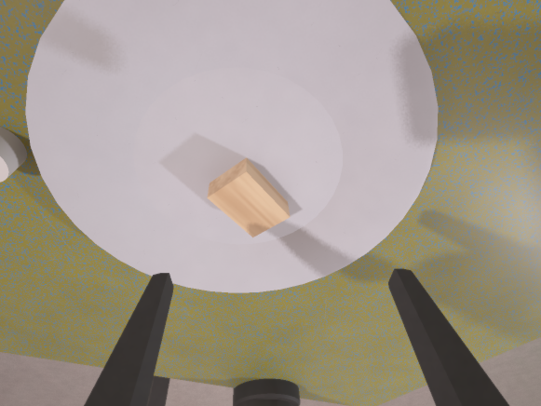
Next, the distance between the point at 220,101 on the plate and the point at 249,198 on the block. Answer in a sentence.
Going straight from the point at 220,101 on the plate to the point at 249,198 on the block covers 52 mm.
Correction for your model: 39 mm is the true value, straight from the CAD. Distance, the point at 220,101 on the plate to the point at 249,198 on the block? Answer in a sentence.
Measured point to point, the point at 220,101 on the plate and the point at 249,198 on the block are 39 mm apart.
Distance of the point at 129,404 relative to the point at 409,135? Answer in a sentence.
A straight line from the point at 409,135 to the point at 129,404 would be 116 mm long.
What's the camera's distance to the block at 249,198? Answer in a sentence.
Seen from the camera, the block at 249,198 lies at a depth of 121 mm.
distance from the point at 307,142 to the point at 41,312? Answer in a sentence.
The segment joining the point at 307,142 and the point at 41,312 has a length of 205 mm.
